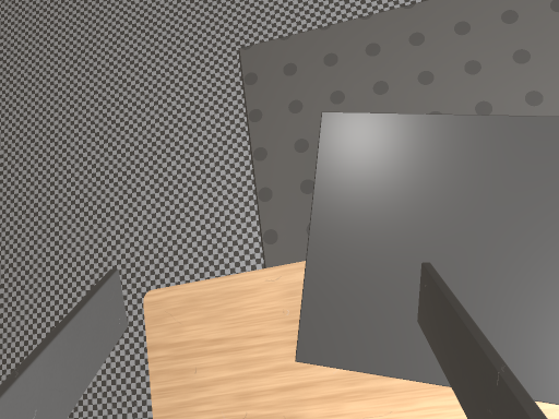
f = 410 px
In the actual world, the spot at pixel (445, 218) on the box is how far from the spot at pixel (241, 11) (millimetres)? 1234 mm
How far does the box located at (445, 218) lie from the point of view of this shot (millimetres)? 304 mm
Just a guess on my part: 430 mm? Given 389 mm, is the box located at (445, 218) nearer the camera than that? yep
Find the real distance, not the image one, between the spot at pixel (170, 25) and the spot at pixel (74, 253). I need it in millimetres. 807 mm
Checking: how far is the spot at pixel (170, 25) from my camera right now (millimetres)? 1376 mm
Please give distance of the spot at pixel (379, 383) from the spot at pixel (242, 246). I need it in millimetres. 855 mm
